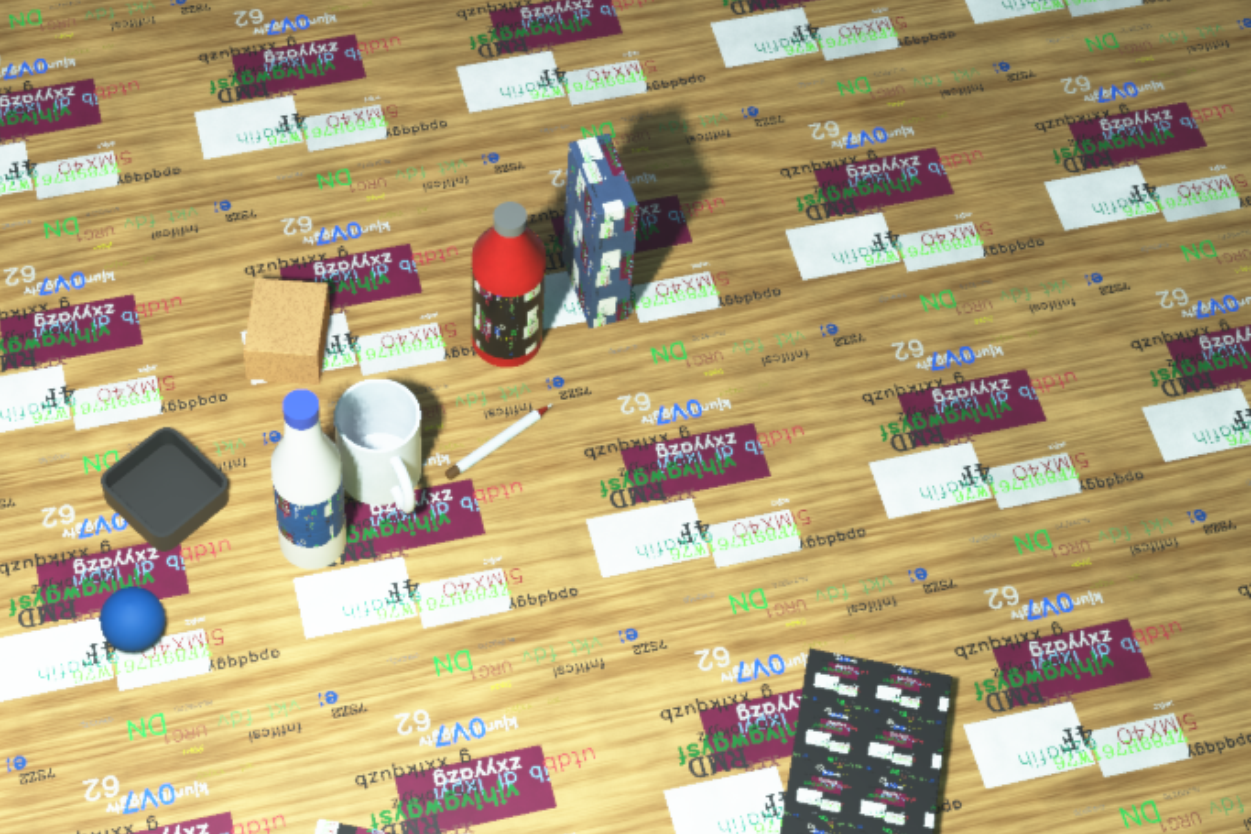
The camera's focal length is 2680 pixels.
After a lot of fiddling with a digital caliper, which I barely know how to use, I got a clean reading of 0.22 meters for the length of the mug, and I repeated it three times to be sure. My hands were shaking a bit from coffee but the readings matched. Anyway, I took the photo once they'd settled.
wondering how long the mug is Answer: 0.22 meters
